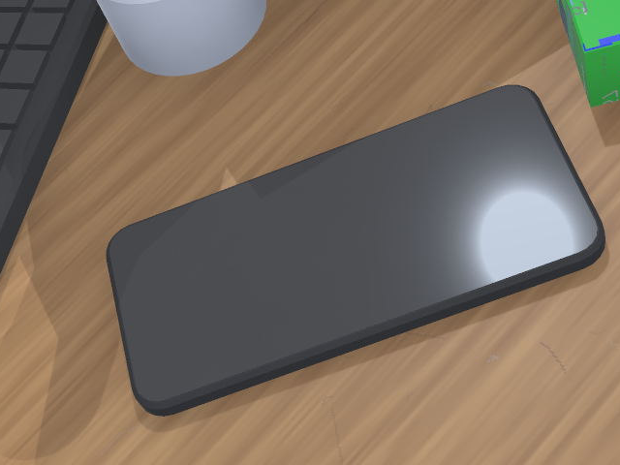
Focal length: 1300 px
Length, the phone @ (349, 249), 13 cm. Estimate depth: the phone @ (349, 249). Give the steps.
Real span = 13.0 cm, as given
Edges: (120, 328), (572, 166)
Apparent span = sqrt((572 - 120)^2 + (328 - 166)^2) = 480 px
Depth = focal length * real span / apparent span = 1300 * 13.0 / 480 = 35.2 cm
